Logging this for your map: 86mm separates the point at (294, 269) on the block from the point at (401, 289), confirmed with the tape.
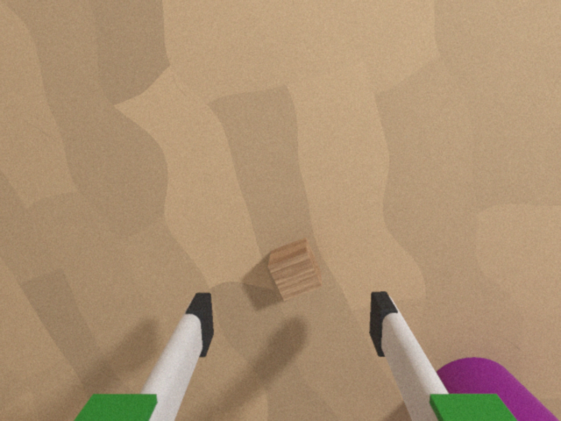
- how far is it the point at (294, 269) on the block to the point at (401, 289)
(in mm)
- It comes to 86mm.
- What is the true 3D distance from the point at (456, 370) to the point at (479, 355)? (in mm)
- Straight line: 24mm.
